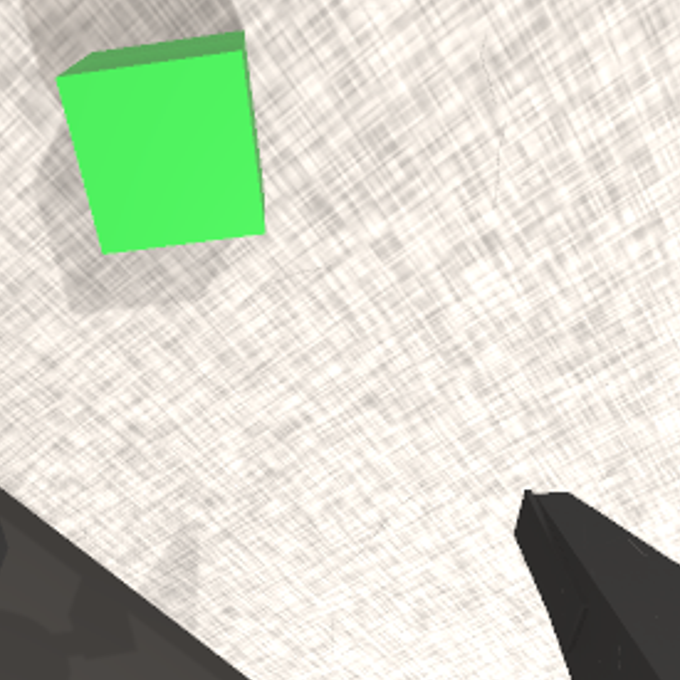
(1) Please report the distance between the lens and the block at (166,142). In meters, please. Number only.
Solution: 0.161
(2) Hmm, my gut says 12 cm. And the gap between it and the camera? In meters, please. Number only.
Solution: 0.161
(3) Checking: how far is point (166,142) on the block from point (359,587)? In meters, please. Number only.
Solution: 0.209
